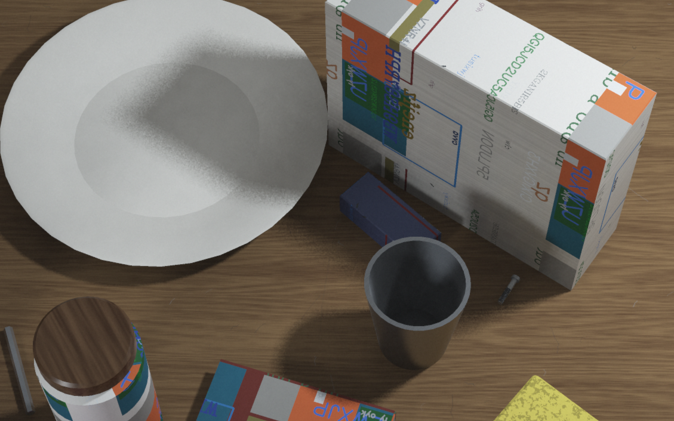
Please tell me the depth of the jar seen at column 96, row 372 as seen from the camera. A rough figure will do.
33in.
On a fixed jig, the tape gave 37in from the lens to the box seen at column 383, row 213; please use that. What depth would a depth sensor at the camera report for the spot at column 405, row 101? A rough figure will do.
35in.
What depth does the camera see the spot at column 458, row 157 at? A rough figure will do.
35in.
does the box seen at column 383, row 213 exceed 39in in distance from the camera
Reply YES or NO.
NO.
